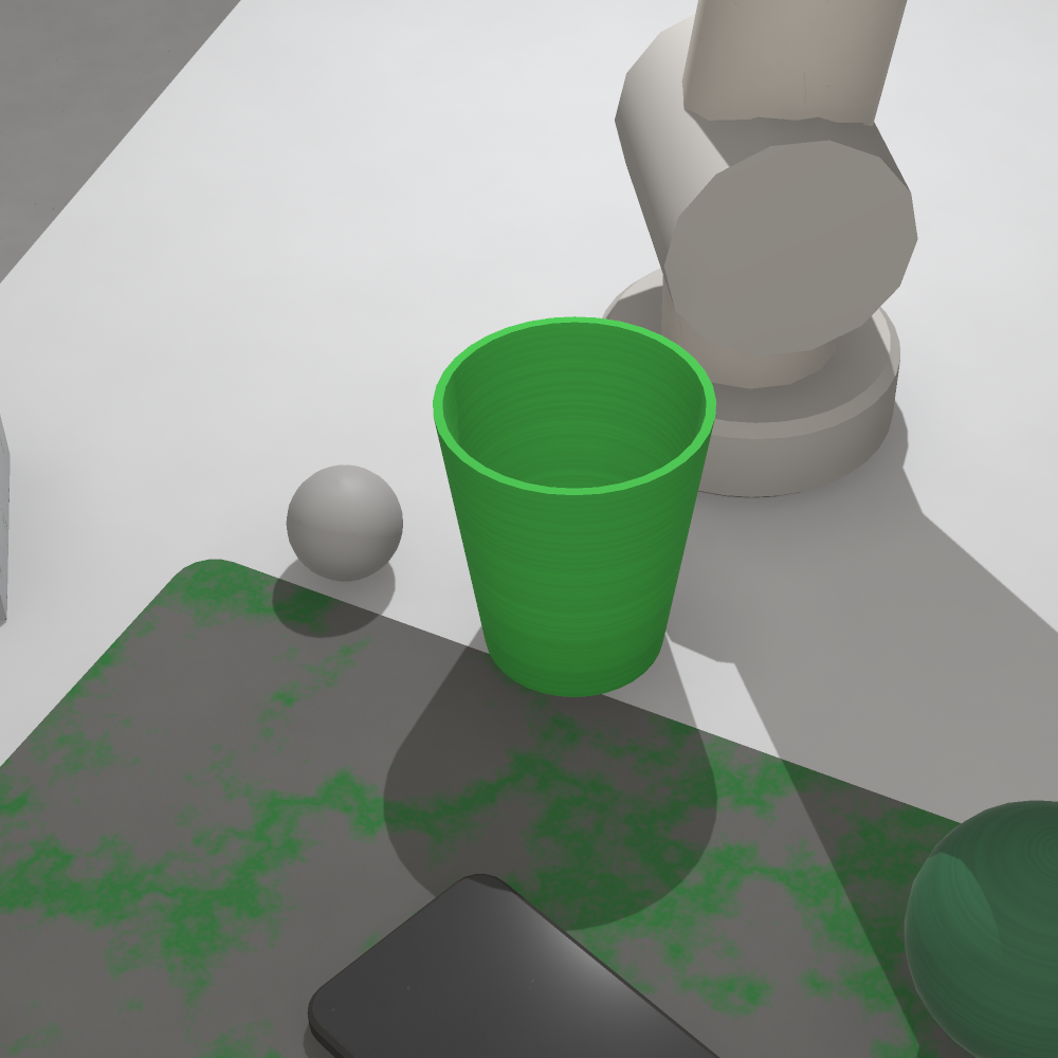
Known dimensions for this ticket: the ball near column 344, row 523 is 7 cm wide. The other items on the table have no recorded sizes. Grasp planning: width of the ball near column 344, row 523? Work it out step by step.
Physical size: about 7.0 cm, as given
So the width is 7.0 cm.
